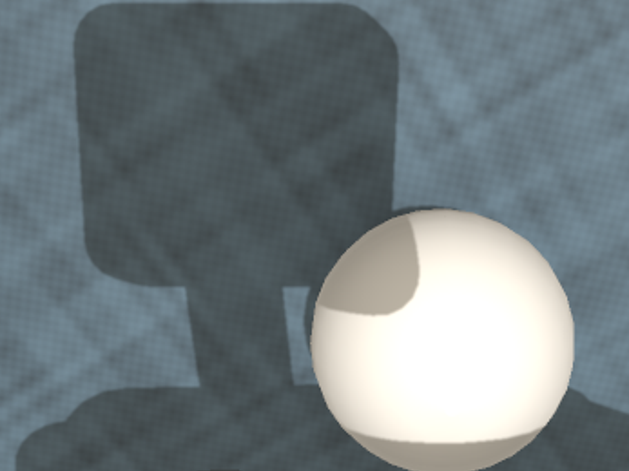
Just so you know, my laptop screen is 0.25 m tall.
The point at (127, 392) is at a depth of 0.178 m.
